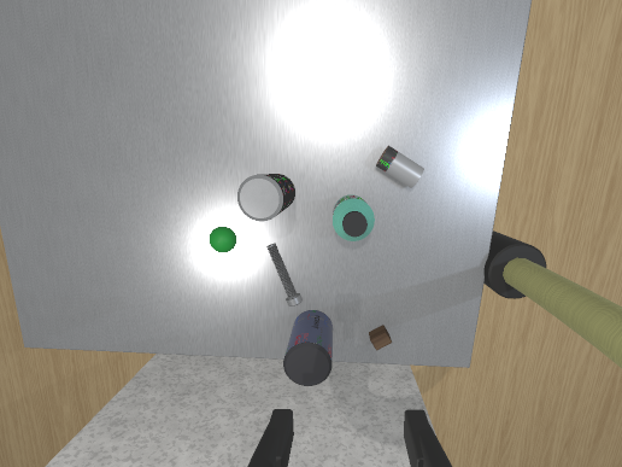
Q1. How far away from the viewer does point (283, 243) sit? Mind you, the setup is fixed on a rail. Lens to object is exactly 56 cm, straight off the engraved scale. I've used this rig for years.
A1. Using the given value, 56 cm.

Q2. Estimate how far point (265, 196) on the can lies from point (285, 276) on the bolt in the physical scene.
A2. 17.6 cm

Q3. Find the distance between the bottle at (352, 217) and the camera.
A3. 42.4 cm from the camera.

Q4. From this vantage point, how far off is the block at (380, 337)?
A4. 54.3 cm.

